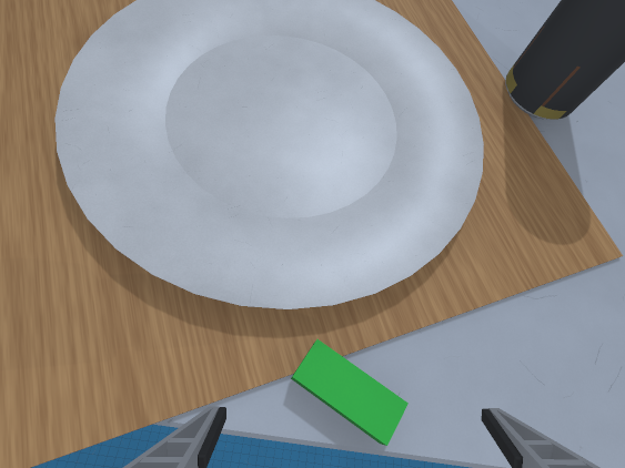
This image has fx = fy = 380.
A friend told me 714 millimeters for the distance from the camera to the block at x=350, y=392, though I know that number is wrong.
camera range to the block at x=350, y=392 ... 166 millimeters
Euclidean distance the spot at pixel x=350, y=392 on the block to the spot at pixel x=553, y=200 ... 179 millimeters
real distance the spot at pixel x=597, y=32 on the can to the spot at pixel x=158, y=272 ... 262 millimeters
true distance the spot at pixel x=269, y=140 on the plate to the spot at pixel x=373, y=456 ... 767 millimeters
